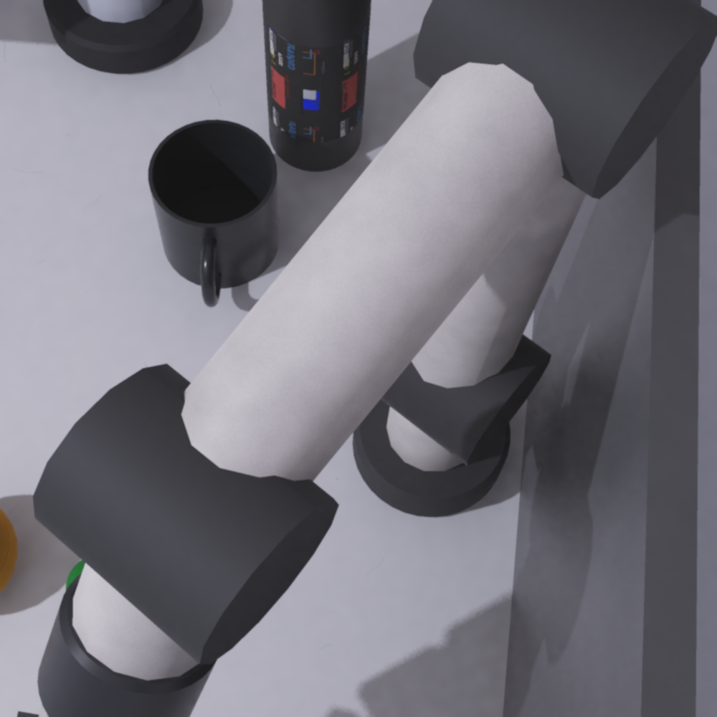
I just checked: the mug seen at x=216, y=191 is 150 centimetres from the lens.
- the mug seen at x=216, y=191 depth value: 150 centimetres
